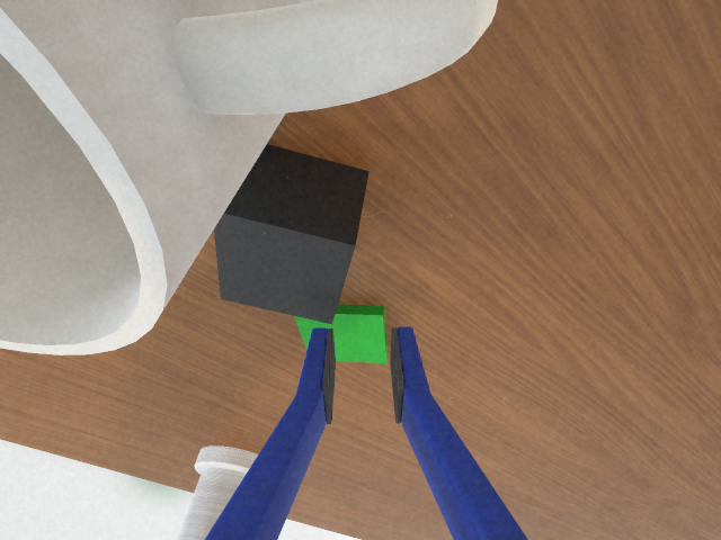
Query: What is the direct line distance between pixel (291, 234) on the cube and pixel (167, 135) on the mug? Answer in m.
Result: Somewhere around 0.072 meters.
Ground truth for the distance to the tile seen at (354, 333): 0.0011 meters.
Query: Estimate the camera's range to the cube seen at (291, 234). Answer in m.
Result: Roughly 0.108 meters.
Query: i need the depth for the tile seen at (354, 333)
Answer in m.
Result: That 0.0011 meters doesn't fit this picture. I'd estimate 0.207 meters.
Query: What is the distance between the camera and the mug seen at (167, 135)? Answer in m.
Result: 0.037 meters.
